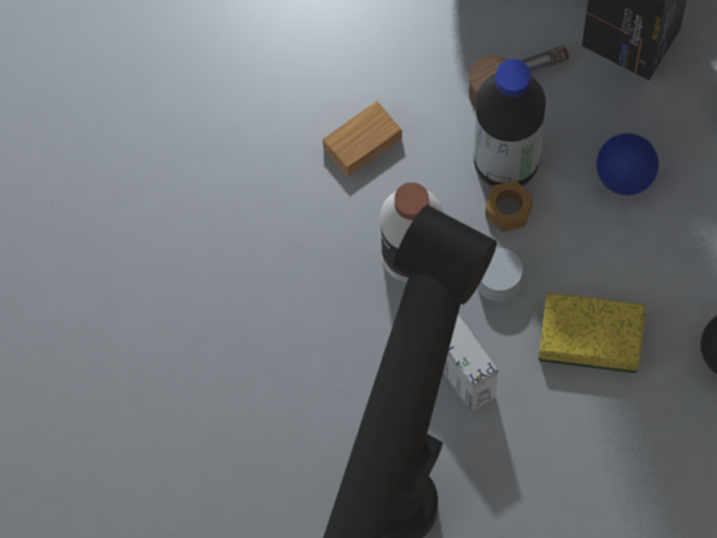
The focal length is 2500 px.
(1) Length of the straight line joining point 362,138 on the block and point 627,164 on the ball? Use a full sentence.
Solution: In the real scene, point 362,138 on the block and point 627,164 on the ball are separated by 0.24 meters, point to point.
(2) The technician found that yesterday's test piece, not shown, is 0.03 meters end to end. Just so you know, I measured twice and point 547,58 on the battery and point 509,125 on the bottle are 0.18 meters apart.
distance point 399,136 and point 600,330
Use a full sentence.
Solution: Going straight from point 399,136 to point 600,330 covers 0.27 meters.
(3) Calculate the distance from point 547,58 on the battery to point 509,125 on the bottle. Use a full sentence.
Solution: In the real scene, point 547,58 on the battery and point 509,125 on the bottle are separated by 0.18 meters, point to point.
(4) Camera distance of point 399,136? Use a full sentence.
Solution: The distance from the camera to point 399,136 is 2.35 meters.
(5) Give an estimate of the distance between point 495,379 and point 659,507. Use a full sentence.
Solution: The segment joining point 495,379 and point 659,507 has a length of 0.19 meters.
